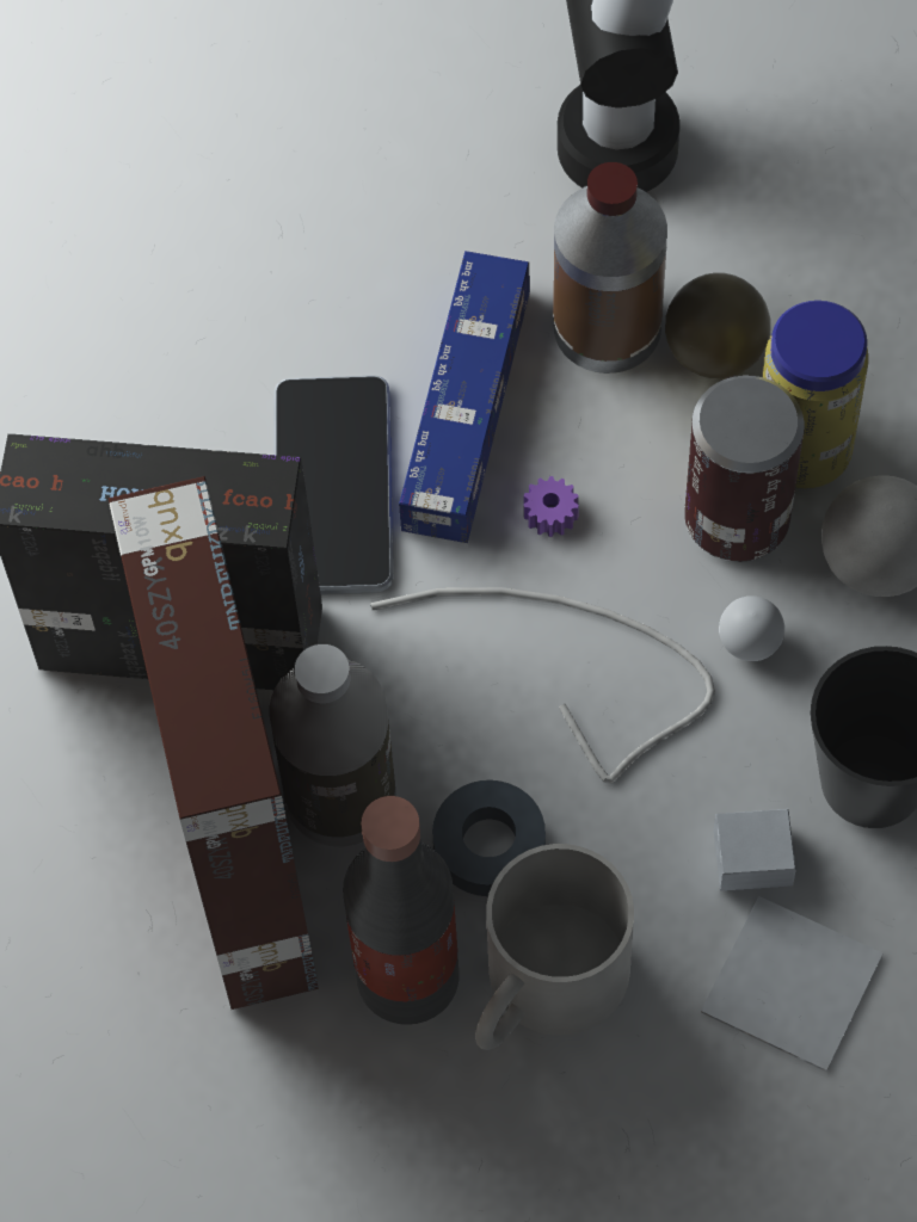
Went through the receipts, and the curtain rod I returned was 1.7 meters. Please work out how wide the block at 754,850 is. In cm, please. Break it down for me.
Distance from the camera ≈ 182.6 cm
Opposite edges: (716, 852), (791, 847)
Span in the image = √((791 - 716)² + (852 - 847)²) = 75 px
Focal length ≈ 3130 px
Real span = distance from the camera · span in the image / focal length = 182.6 · 75 / 3130 = 4.4 cm
